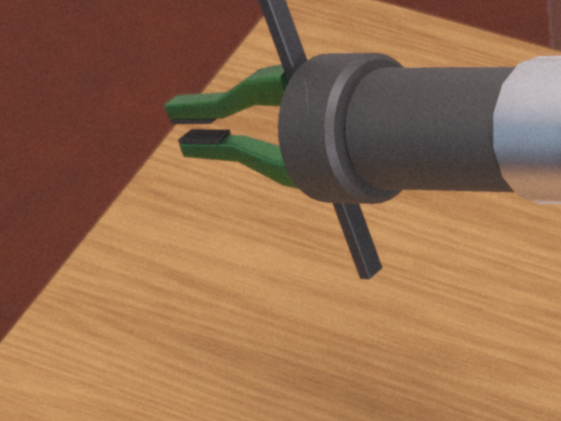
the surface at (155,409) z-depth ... 1.55 m
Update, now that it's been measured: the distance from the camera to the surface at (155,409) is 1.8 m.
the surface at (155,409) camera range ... 1.8 m
